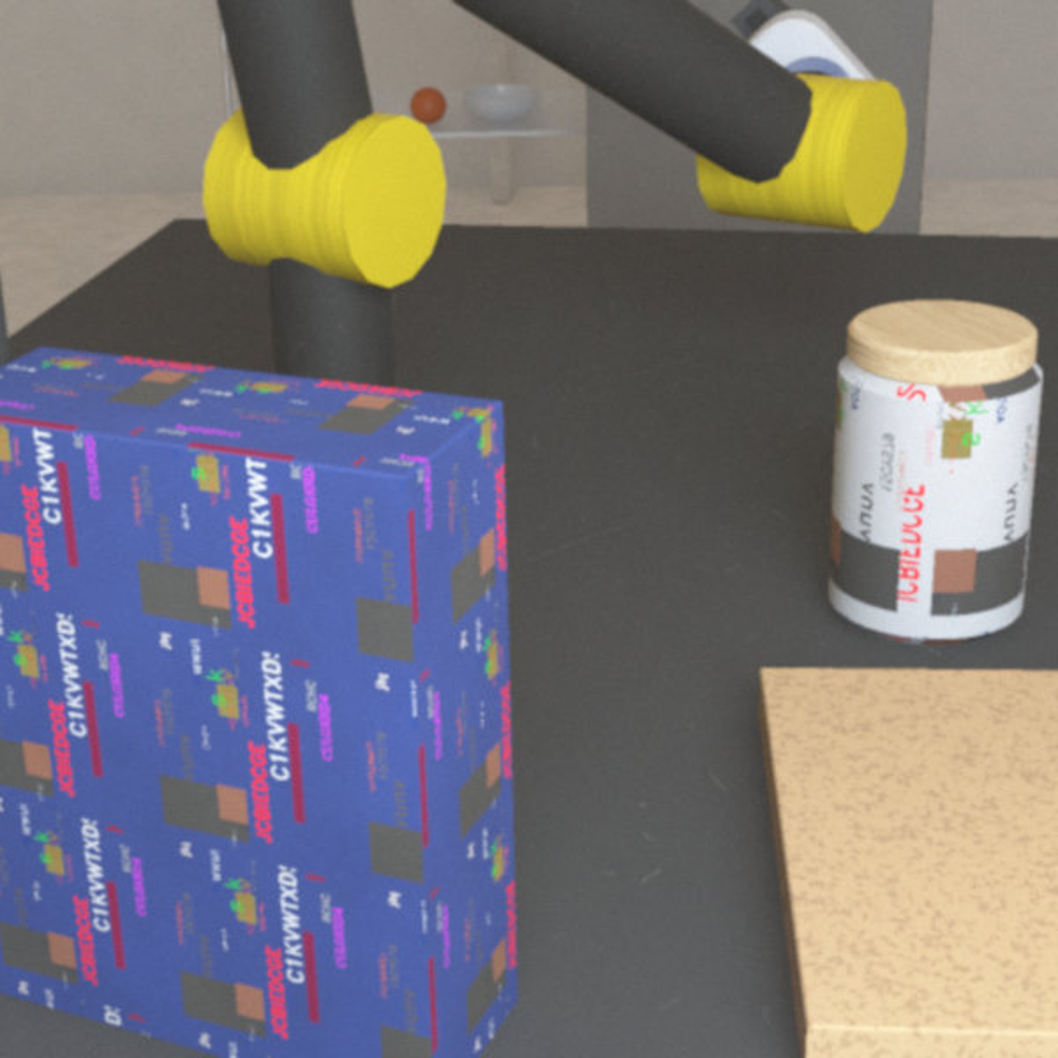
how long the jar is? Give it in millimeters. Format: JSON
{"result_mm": 149}
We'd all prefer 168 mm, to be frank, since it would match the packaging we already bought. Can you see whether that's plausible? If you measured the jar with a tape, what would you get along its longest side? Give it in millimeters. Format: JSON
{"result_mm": 149}
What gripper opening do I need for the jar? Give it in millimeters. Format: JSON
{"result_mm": 82}
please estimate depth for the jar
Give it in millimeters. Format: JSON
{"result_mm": 838}
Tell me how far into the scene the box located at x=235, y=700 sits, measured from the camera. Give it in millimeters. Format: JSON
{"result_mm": 576}
